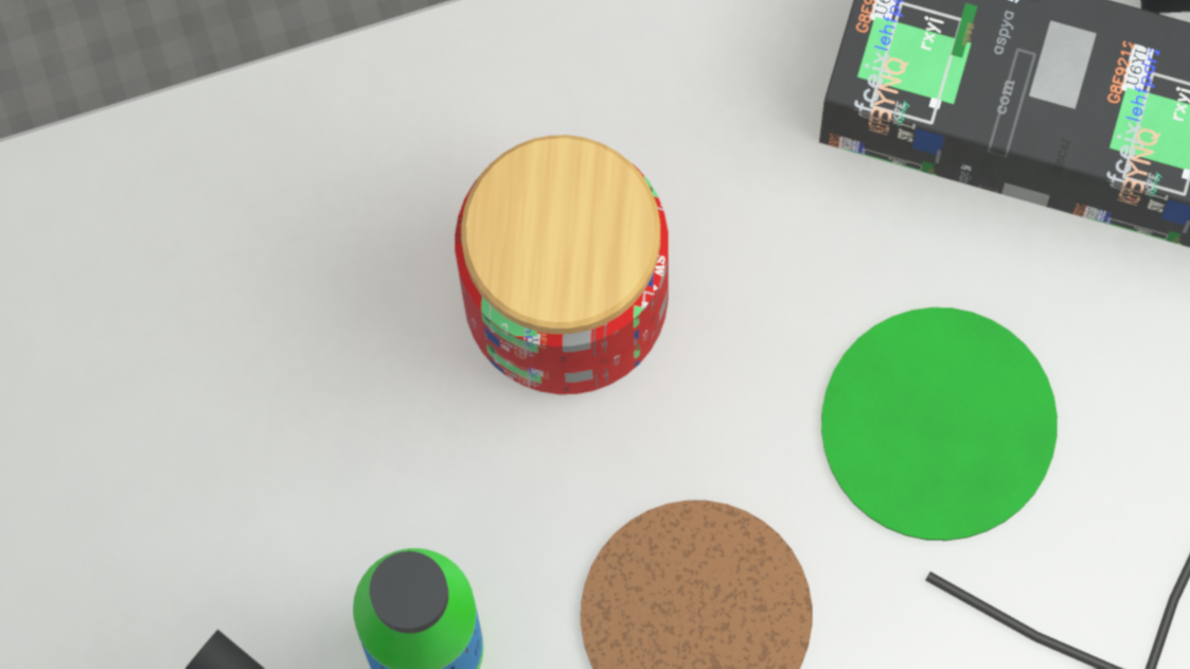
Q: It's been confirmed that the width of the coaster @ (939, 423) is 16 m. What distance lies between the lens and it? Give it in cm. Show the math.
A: 16 m can't be right, so I'll go by the picture.
True size ≈ 9.7 cm
Edge pixels: (821, 423), (1057, 423)
Apparent size = 1057 − 821 = 236 px
Focal length ≈ 5240 px
Depth = focal length × true size / apparent size = 5240 × 9.7 / 236 = 215.4 cm
